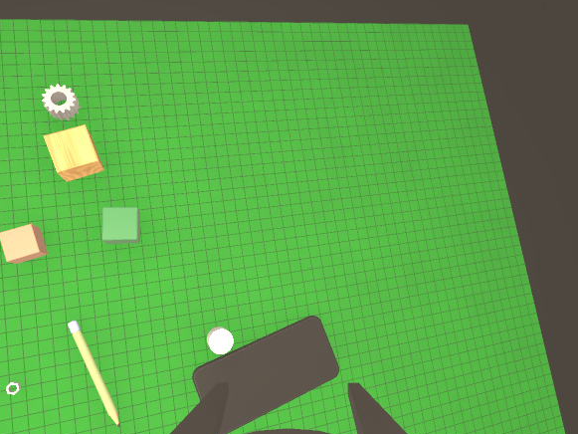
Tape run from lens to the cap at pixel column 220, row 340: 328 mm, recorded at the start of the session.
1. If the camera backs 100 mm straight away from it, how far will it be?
That would be 428 mm.
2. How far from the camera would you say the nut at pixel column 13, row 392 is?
302 mm from the camera.
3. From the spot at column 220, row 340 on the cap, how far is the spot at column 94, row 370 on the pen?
I get 98 mm.
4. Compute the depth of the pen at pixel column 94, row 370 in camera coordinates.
316 mm.
